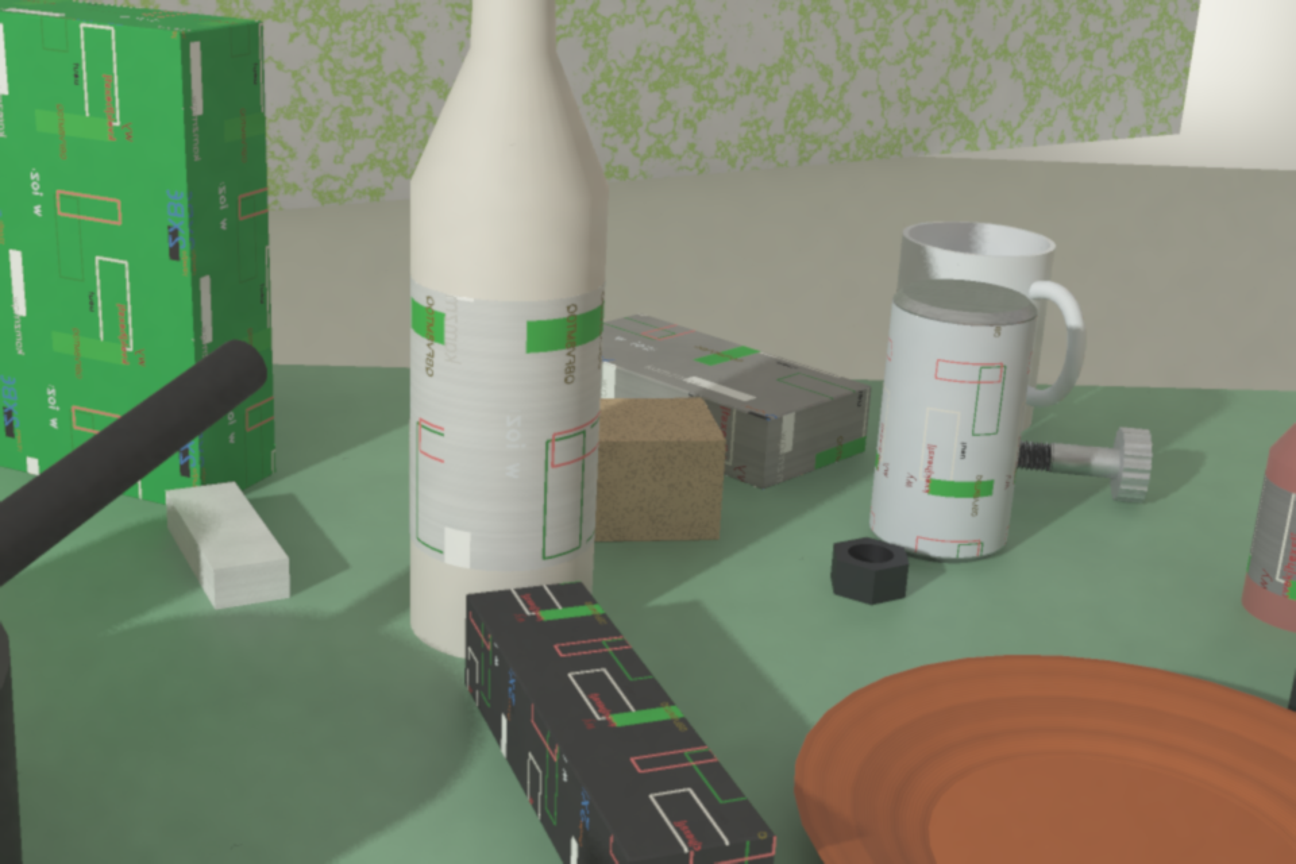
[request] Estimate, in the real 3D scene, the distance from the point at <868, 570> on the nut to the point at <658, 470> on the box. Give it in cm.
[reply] They're about 11.1 cm apart.
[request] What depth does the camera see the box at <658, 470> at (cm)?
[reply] The camera is 77.6 cm from the box at <658, 470>.
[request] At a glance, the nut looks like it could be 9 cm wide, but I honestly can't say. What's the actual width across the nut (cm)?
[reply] Roughly 3.3 cm.
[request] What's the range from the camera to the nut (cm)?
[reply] Approximately 73.1 cm.
